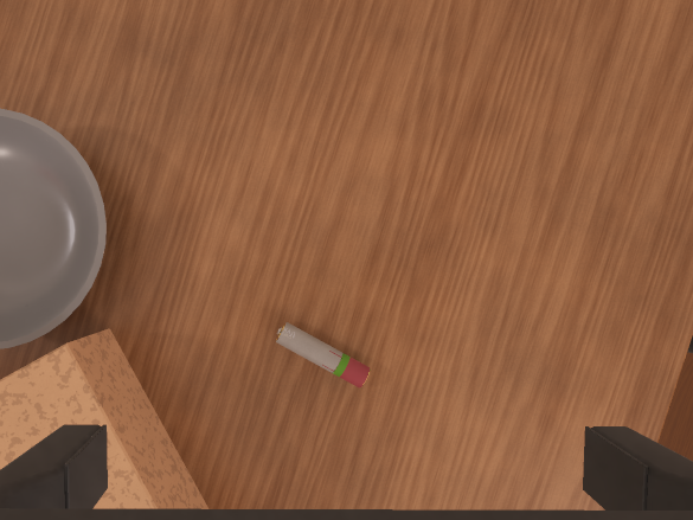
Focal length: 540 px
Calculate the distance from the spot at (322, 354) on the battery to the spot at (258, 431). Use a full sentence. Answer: The straight-line distance between the spot at (322, 354) on the battery and the spot at (258, 431) is 4.9 cm.
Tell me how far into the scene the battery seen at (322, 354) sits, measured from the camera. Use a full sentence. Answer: The camera is separated from the battery seen at (322, 354) by 24.3 cm.
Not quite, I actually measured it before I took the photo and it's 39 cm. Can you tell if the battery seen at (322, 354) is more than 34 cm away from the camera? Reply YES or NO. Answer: YES
